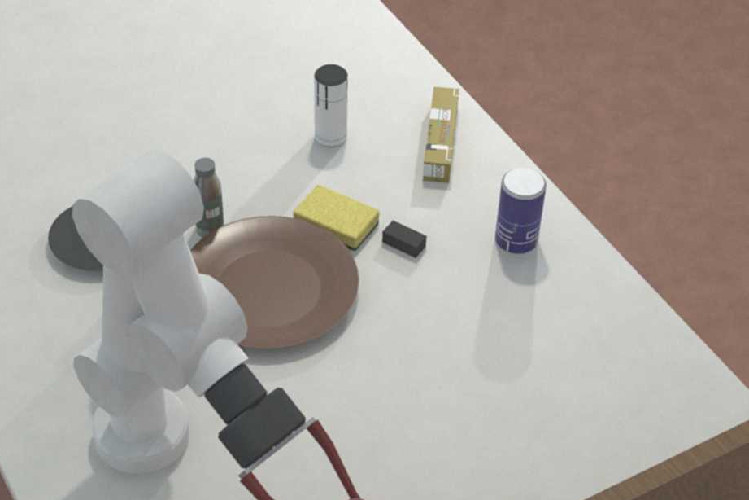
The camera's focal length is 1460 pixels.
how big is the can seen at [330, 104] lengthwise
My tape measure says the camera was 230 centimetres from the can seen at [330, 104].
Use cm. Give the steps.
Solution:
Depth ≈ 230.0 cm (from the question)
Edge pixels: (330, 63), (330, 146)
Apparent size = 146 − 63 = 83 px
True size = depth × apparent size ÷ focal length = 230.0 × 83 ÷ 1460 = 13.1 cm
